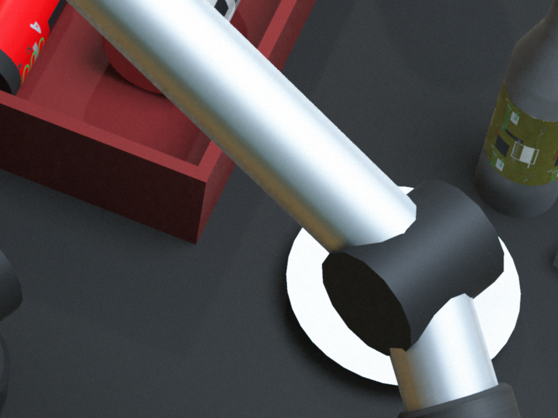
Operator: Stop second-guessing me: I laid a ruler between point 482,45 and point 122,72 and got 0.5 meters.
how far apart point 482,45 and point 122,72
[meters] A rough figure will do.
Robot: 0.5 meters
